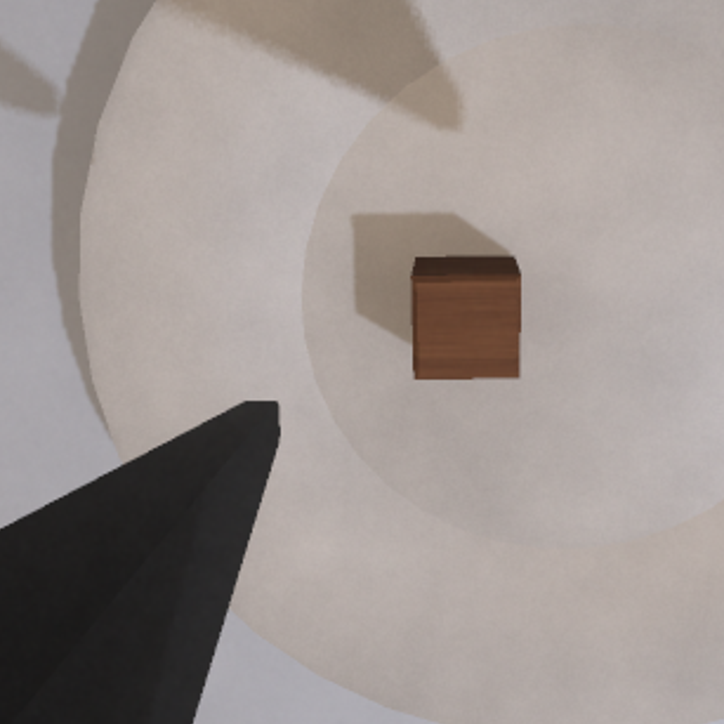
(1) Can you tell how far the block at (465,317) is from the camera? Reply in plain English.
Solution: Depth: 0.183 m.
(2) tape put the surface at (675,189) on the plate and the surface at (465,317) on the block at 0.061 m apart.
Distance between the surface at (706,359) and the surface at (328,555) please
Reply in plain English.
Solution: I get 0.111 m.
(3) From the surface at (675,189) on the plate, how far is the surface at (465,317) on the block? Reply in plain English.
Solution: 0.061 m
